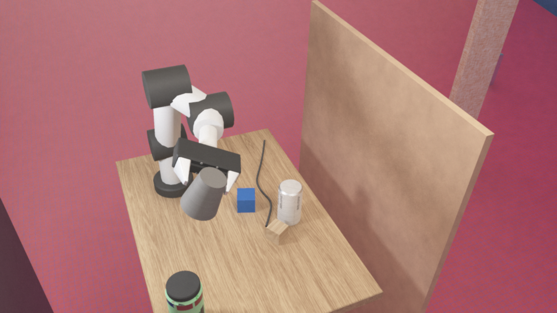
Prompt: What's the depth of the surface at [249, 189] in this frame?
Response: 135 centimetres.

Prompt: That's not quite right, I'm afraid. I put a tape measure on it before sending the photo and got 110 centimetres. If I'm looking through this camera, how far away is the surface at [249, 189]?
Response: 110 centimetres.

